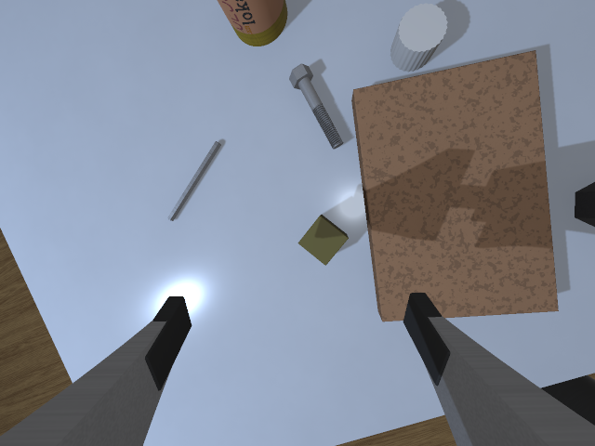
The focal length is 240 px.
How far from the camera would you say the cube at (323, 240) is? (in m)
The camera is 0.178 m from the cube at (323, 240).
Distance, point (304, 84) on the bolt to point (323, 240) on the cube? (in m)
It comes to 0.123 m.
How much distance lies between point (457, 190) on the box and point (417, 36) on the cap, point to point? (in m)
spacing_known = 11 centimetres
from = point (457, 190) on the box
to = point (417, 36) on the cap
Straight line: 0.11 m.
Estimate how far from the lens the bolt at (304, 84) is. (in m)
It's 0.19 m away.
